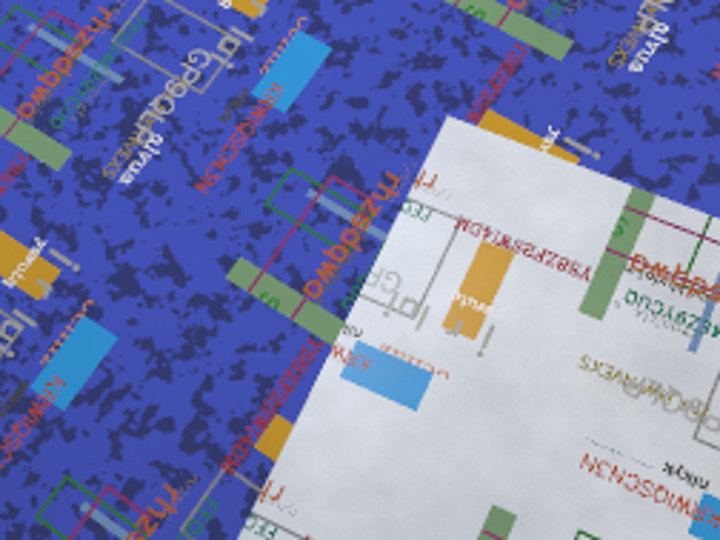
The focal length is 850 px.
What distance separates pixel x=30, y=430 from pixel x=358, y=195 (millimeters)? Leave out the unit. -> 194
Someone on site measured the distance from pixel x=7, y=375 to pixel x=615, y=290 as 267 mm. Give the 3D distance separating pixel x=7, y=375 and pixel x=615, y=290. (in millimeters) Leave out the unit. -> 267
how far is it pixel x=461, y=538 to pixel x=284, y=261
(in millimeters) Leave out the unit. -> 142
